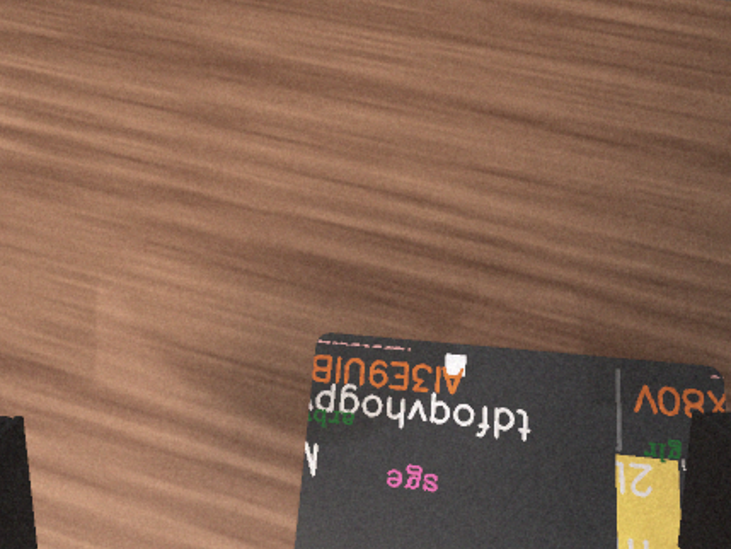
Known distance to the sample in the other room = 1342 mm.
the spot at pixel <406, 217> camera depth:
158 mm.
